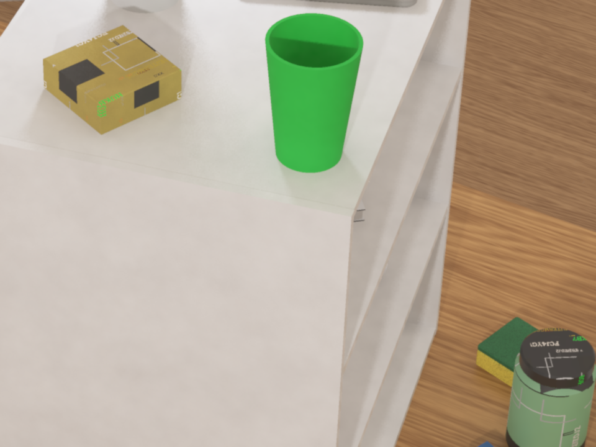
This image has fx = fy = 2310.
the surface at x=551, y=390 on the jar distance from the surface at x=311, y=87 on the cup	0.56m
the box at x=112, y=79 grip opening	0.09m
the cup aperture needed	0.06m
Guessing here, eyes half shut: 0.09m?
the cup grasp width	0.06m
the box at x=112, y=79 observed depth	1.75m
